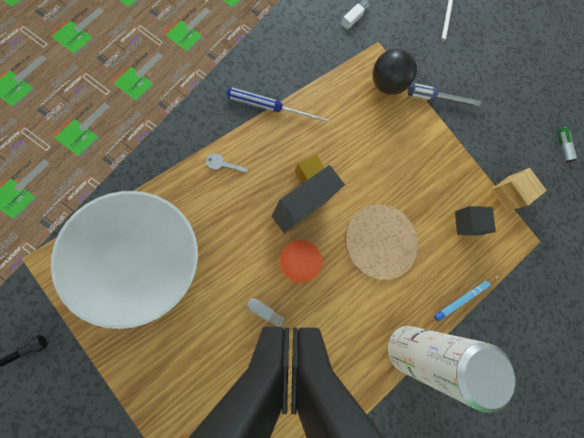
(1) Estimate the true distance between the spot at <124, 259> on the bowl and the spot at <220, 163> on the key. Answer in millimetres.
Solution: approximately 152 mm
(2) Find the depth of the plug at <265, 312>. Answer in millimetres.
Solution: approximately 363 mm
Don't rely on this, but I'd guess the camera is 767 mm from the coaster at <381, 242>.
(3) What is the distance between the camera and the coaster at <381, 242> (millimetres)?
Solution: approximately 413 mm
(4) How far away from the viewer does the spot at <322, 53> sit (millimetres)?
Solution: approximately 461 mm
